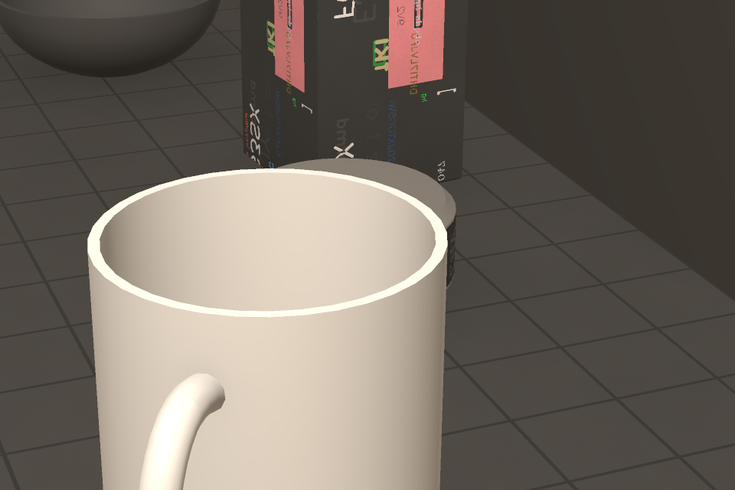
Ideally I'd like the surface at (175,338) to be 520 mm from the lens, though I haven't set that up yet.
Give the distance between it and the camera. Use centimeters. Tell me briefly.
The camera is separated from the surface at (175,338) by 39.6 cm.
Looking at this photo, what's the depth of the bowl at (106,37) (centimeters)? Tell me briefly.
The distance from the camera to the bowl at (106,37) is 83.1 cm.
